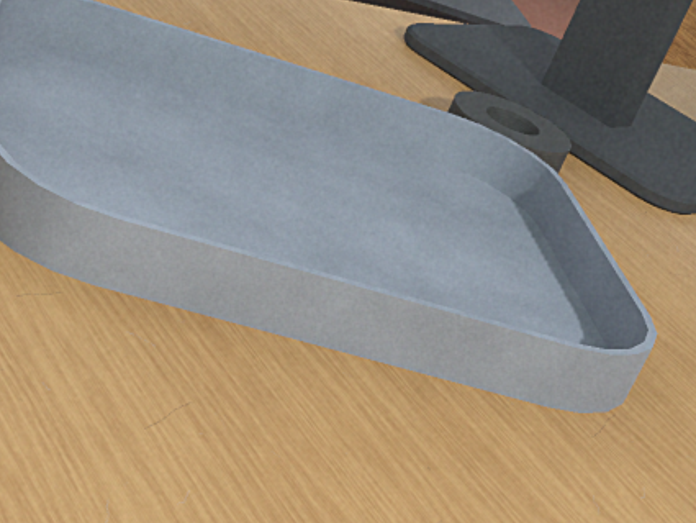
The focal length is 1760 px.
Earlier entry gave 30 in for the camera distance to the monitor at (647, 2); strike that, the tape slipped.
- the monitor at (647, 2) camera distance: 41 in
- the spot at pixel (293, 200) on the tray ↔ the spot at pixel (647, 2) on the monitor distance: 14 in
